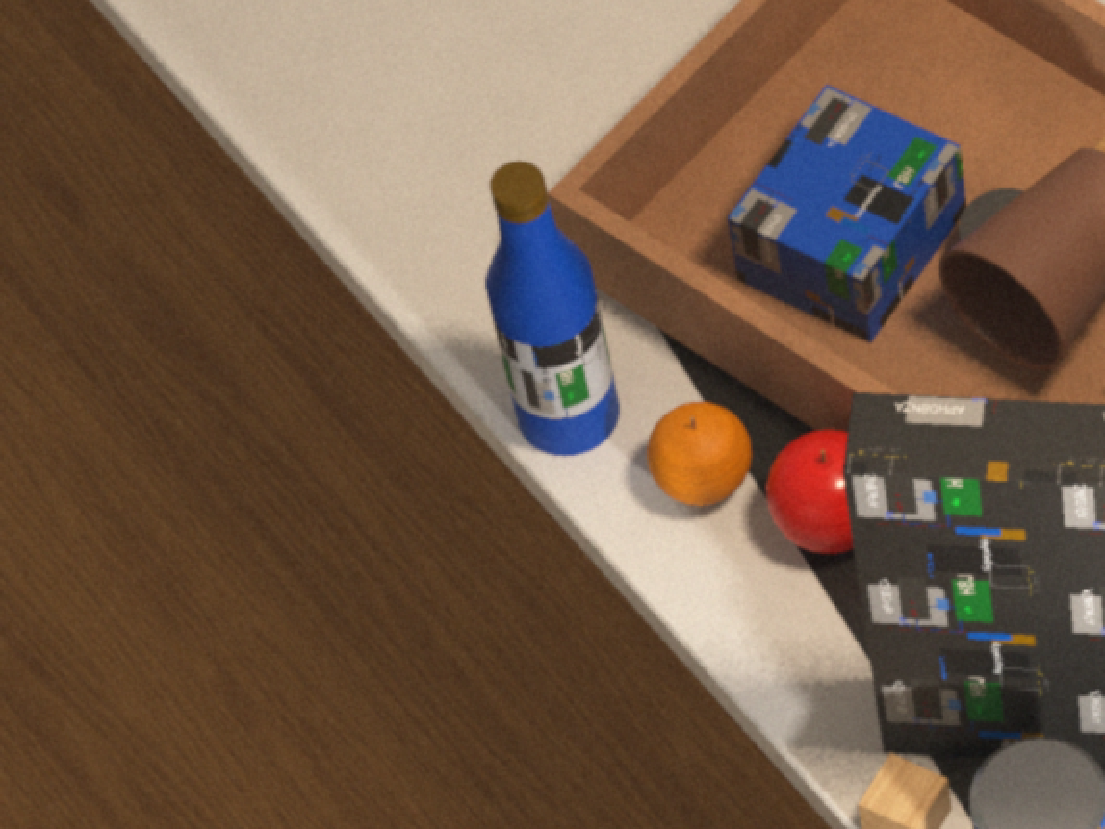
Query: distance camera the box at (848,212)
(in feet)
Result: That's 10.1 feet.
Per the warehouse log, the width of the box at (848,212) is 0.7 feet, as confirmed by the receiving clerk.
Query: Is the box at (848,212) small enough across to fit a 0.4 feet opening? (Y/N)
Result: N
